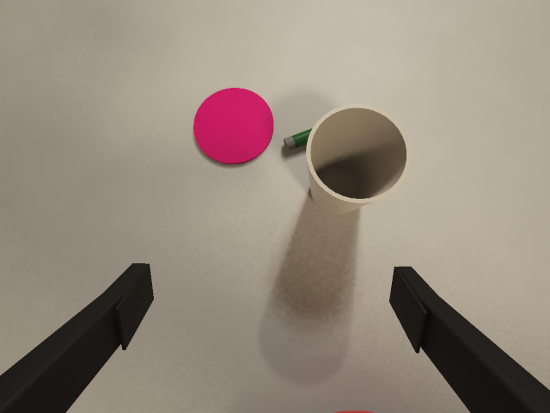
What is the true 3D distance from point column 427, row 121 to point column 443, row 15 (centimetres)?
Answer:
12.9 cm
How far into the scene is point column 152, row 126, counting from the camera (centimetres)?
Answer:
37.2 cm
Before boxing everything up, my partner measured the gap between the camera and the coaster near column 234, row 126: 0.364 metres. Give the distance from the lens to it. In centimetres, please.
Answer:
36.4 cm
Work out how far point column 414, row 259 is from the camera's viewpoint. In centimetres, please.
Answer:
33.6 cm
